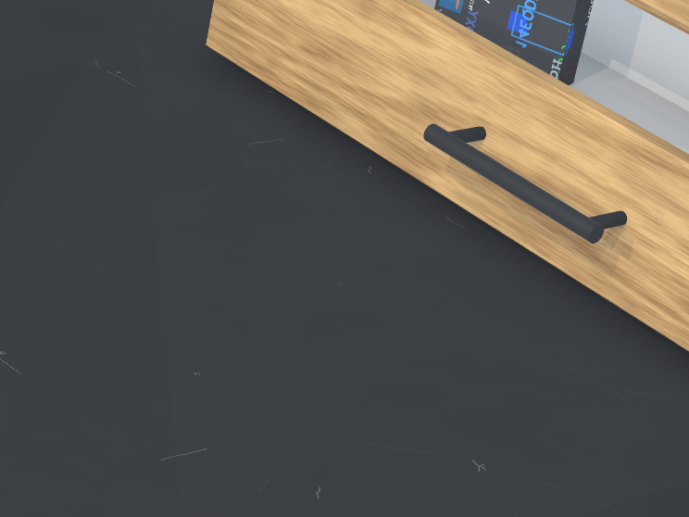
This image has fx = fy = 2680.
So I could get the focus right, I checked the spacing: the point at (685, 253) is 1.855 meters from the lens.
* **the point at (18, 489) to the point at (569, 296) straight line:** 0.53 meters
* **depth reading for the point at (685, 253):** 1.855 meters
